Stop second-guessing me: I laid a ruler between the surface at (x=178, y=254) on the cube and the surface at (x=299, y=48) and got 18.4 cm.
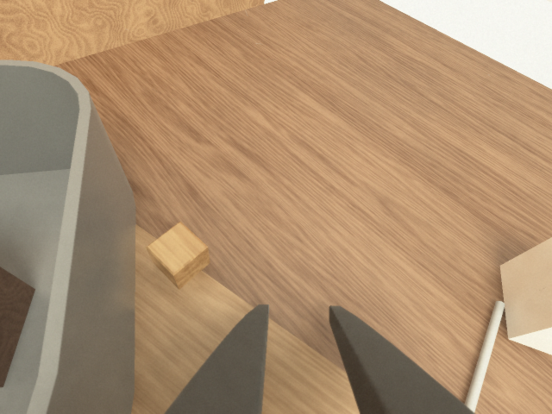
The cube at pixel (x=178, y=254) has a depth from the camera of 10.5 cm.
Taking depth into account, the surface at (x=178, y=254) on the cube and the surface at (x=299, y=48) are 18.4 cm apart.
